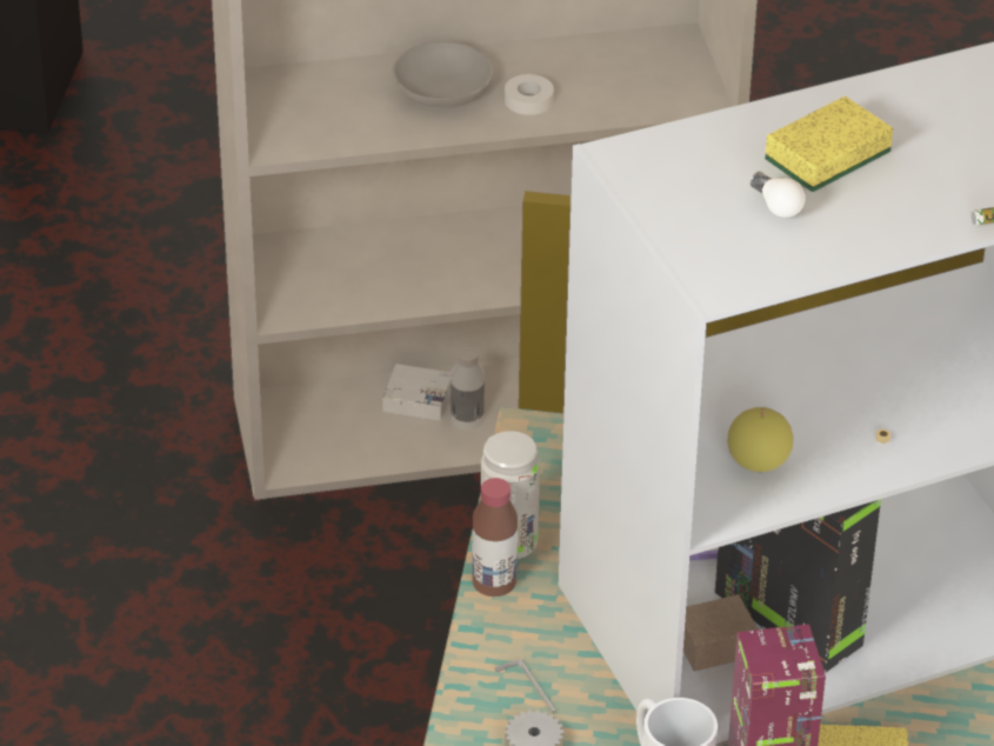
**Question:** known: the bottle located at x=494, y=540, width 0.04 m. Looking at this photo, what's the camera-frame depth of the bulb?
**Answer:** The depth is 2.6 m.

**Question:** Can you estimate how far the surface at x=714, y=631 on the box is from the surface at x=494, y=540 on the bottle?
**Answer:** 0.22 m

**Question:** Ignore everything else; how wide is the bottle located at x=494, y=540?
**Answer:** The stated value is 0.04 m.

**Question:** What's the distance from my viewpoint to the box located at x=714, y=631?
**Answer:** The depth is 2.93 m.

